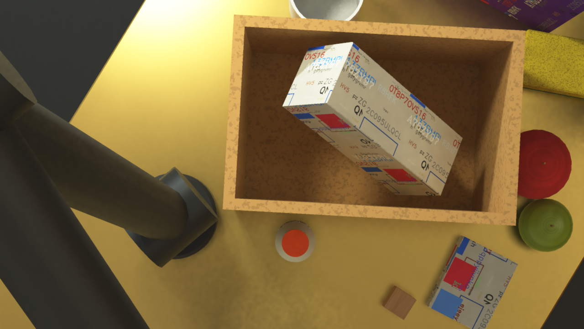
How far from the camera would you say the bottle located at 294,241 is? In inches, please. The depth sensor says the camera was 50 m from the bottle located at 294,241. Roughly 50.2 inches. The 50 m figure must have the wrong number or unit.
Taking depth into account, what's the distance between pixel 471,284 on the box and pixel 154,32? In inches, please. around 19.2 inches
